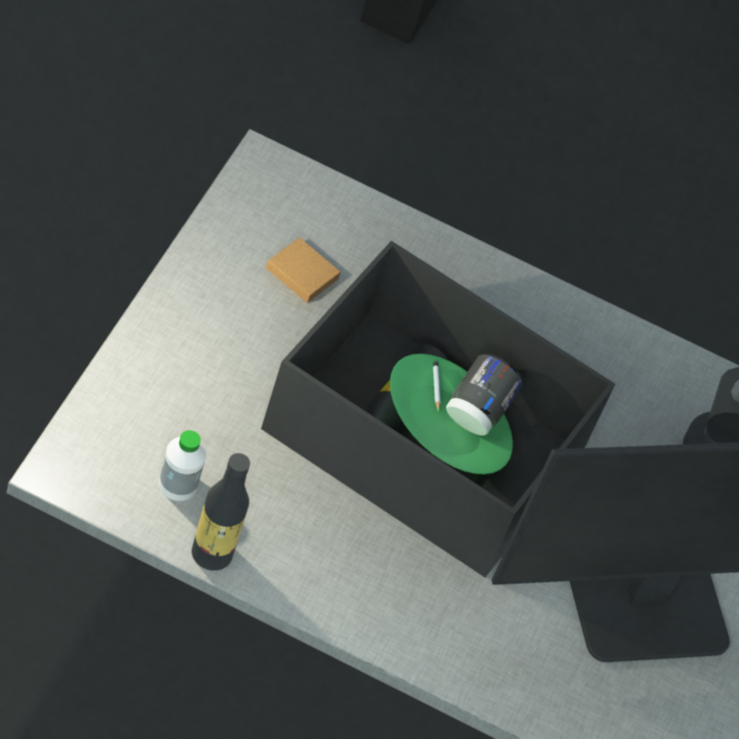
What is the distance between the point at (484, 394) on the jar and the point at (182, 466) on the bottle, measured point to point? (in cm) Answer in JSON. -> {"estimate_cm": 46}
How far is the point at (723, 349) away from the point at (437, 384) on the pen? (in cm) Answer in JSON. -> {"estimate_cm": 138}
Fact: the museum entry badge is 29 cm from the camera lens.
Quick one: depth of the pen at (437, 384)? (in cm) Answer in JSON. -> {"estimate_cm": 392}
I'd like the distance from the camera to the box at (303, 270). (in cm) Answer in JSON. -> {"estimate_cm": 406}
